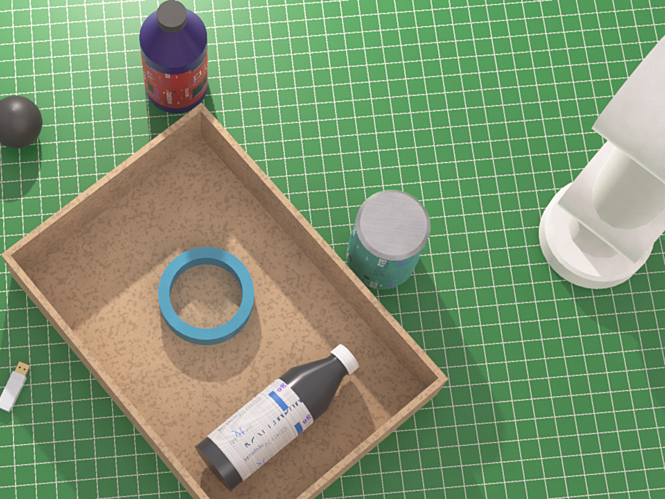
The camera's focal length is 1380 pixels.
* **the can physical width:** 0.07 m
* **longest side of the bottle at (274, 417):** 0.18 m
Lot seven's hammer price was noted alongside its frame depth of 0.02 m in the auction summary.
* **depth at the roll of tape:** 1.44 m
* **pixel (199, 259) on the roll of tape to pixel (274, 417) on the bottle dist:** 0.19 m
